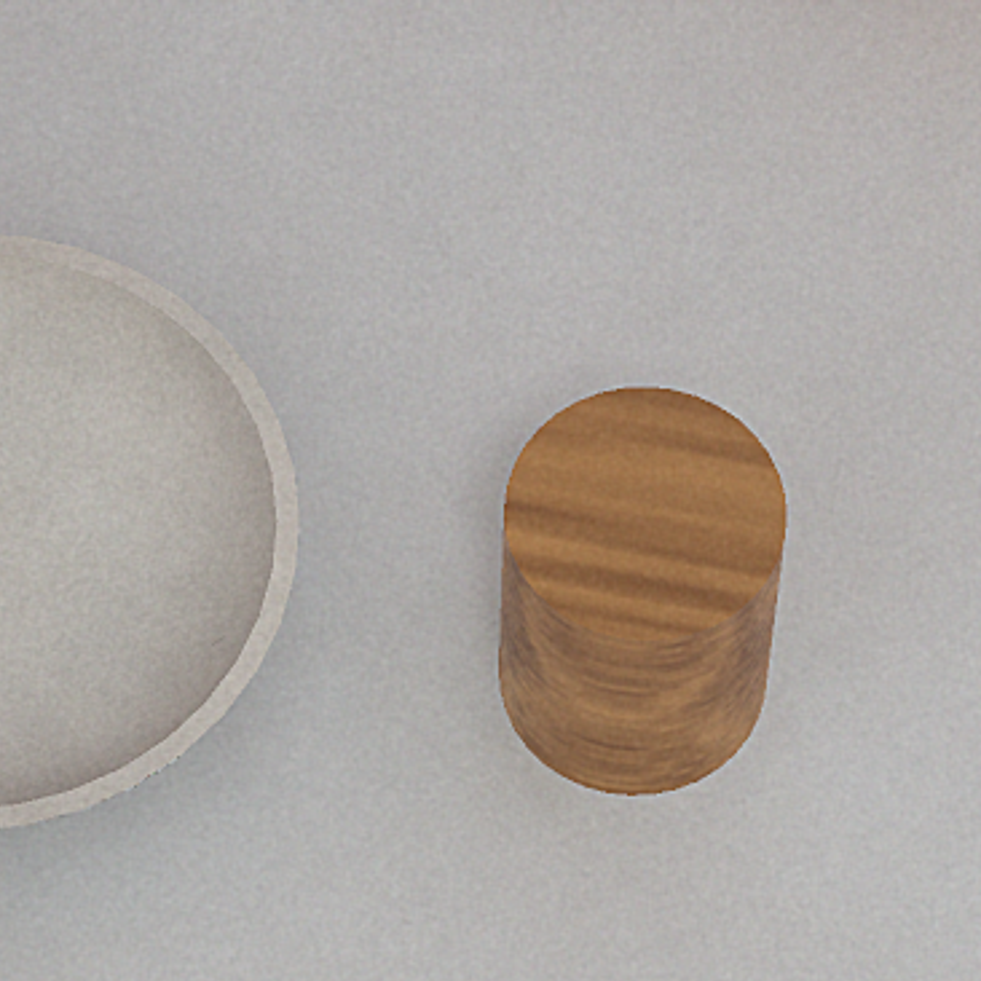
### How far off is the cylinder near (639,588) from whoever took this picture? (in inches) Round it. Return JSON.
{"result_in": 32}

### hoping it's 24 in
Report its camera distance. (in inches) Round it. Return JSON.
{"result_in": 32}

